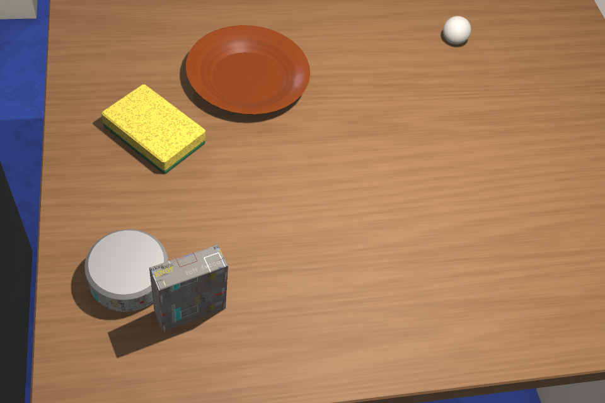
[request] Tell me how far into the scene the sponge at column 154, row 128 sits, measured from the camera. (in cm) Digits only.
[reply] 88.1
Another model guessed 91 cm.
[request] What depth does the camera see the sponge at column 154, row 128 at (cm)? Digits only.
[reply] 88.1
